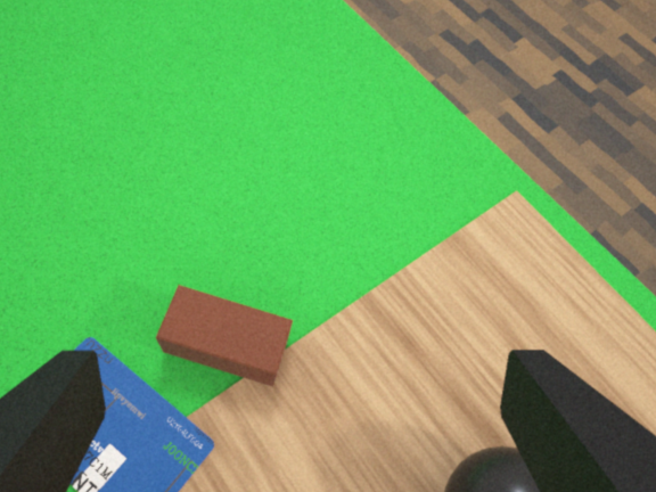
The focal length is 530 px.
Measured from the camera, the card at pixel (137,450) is 244 mm away.
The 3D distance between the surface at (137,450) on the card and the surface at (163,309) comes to 72 mm.
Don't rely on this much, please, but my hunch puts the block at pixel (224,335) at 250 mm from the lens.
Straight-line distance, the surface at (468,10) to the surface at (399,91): 1586 mm.
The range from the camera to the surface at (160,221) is 302 mm.
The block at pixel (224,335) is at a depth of 248 mm.
